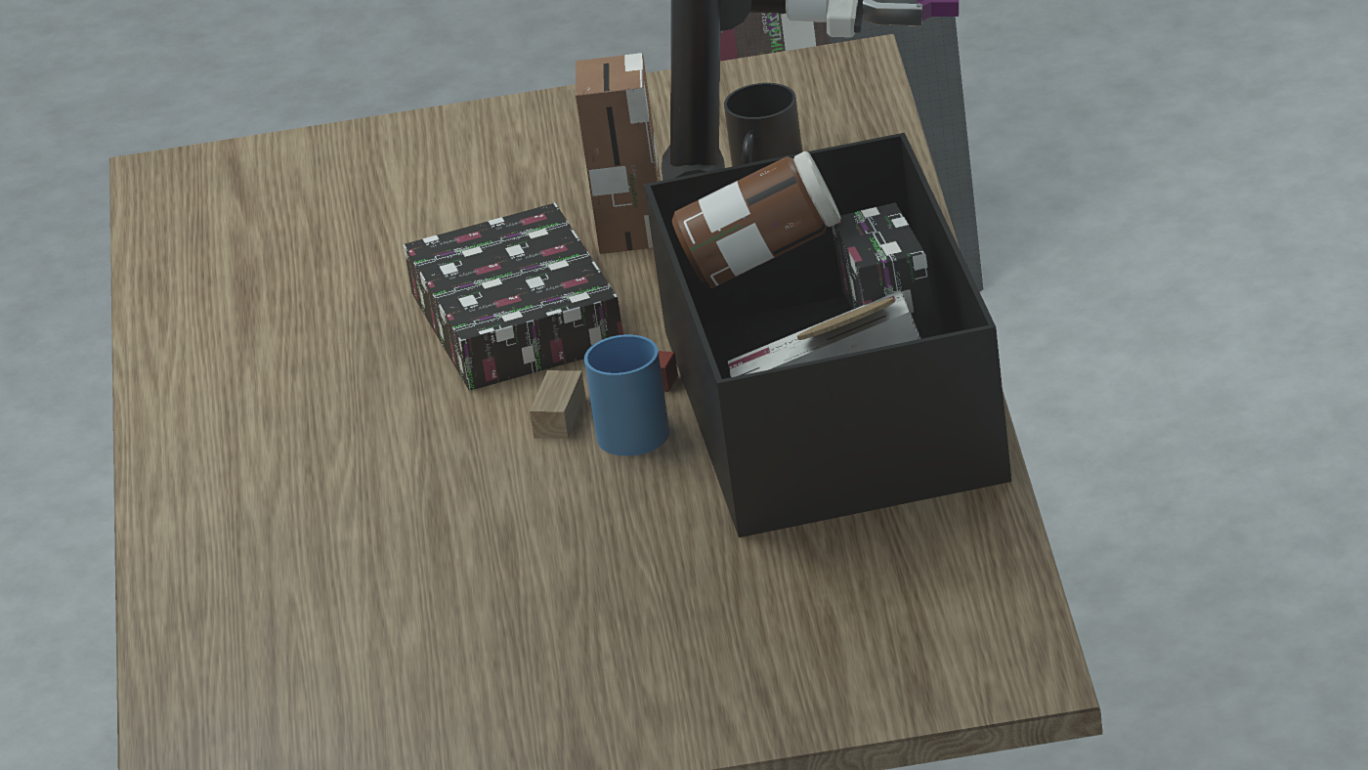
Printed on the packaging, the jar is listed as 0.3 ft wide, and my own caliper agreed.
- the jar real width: 0.3 ft.
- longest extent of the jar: 0.6 ft.
